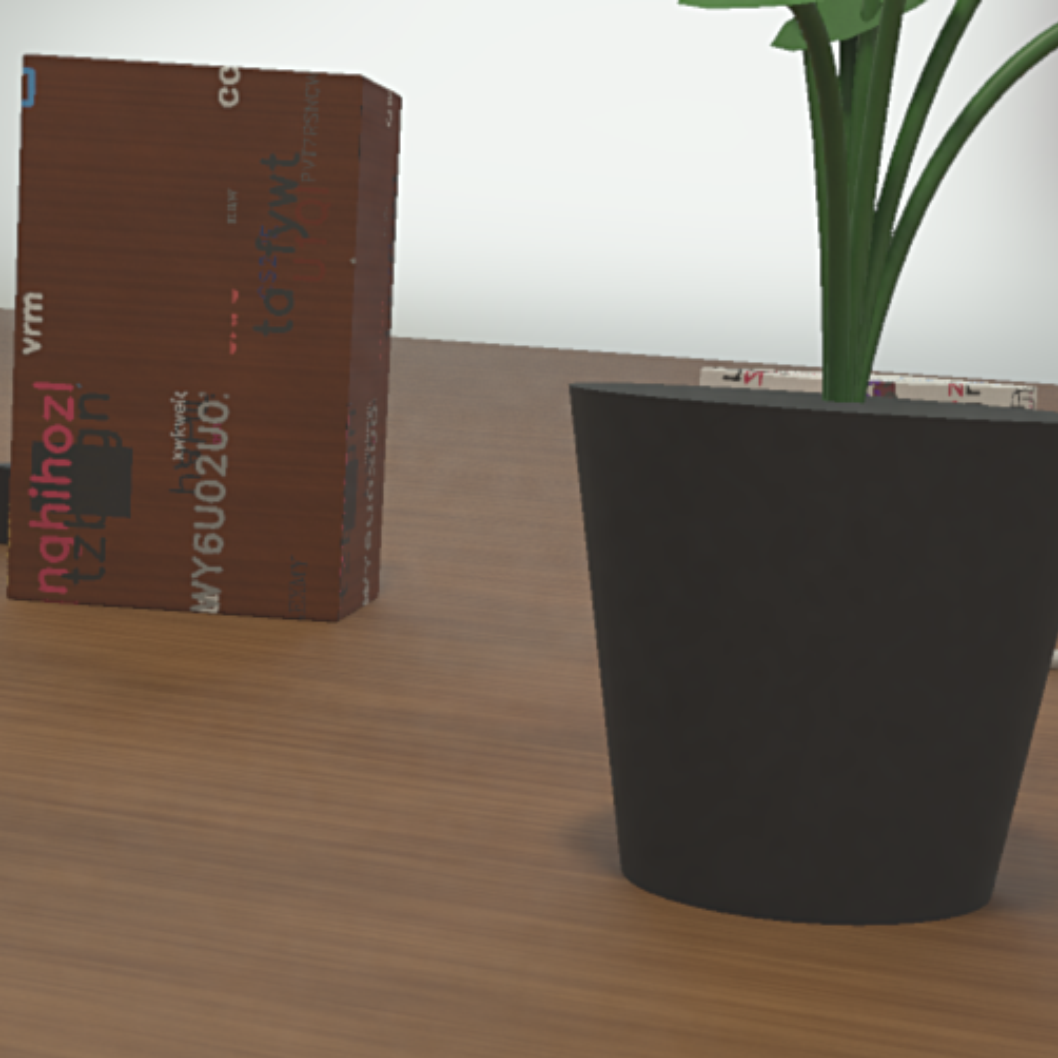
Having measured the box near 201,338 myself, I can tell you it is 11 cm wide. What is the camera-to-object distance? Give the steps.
Real size = 11.0 cm (as stated)
Endpoints: (15, 330), (388, 348)
Apparent size = sqrt((388 - 15)^2 + (348 - 330)^2) = 373 px
Focal length ≈ 2490 px
Depth = focal length * real size / apparent size = 2490 * 11.0 / 373 = 73.4 cm
